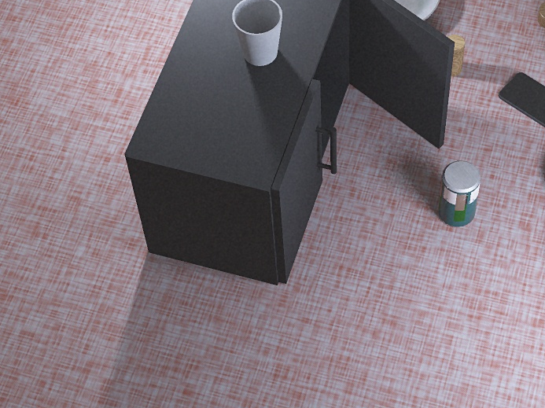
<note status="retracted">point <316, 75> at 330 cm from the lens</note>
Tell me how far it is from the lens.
260 cm
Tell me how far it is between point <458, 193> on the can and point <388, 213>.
17 cm
